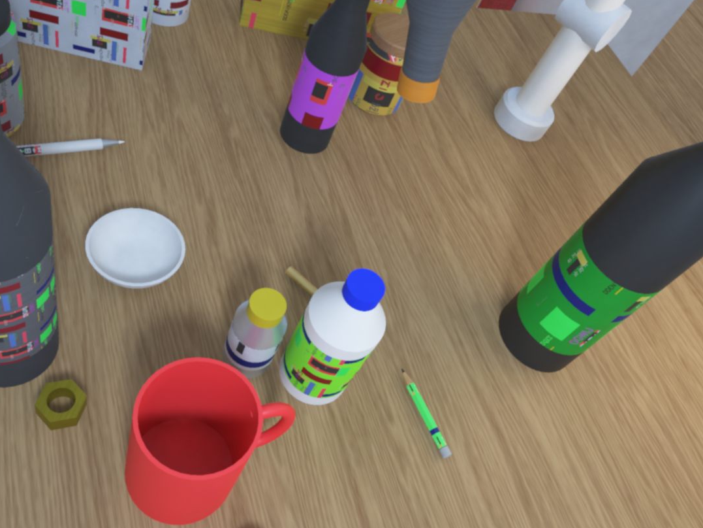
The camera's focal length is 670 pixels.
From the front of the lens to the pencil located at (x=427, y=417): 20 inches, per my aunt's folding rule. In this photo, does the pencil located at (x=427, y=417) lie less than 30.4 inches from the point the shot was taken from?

Yep.

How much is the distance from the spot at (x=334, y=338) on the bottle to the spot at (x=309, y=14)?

16.9 inches.

